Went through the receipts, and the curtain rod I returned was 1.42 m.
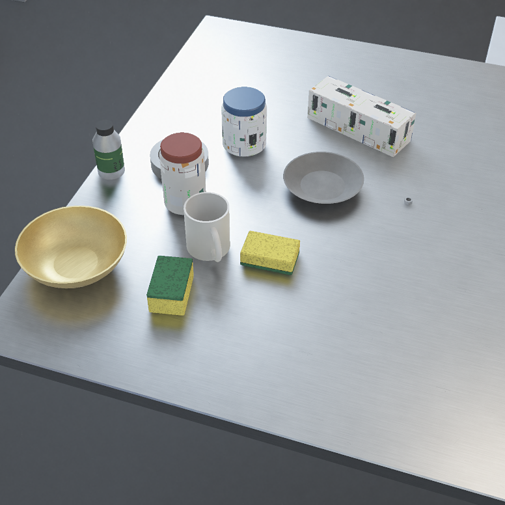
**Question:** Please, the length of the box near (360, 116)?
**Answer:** roughly 0.21 m

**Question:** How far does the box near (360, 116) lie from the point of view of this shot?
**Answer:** roughly 1.49 m

